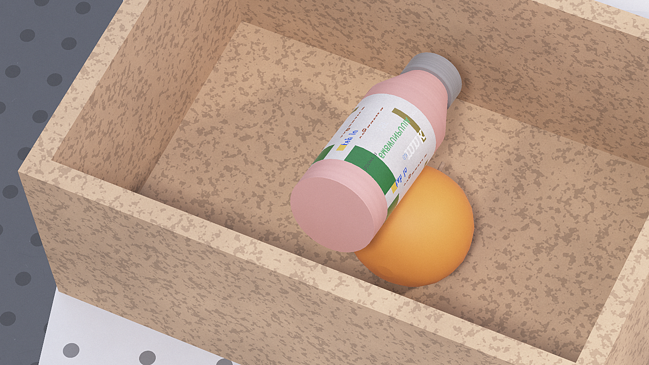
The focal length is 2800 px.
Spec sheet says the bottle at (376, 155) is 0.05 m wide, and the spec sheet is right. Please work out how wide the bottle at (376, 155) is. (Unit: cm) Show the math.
Real size = 5.0 cm (as stated)
There's nothing to calculate: the width is 5.0 cm.
